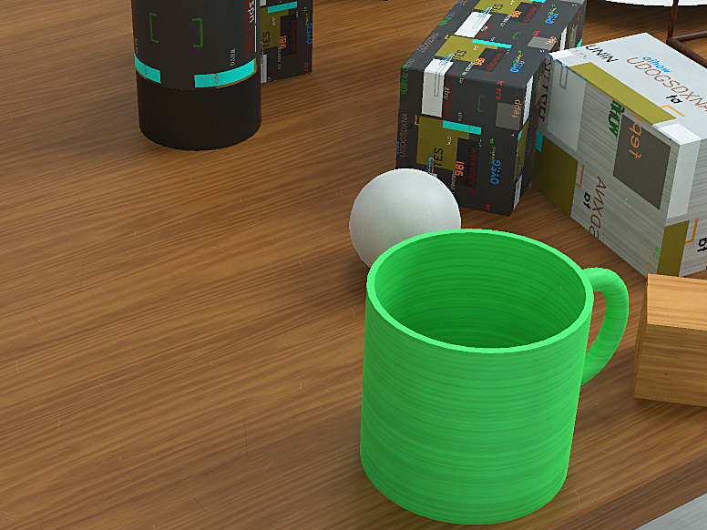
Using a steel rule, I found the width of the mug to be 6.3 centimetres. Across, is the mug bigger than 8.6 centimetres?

No

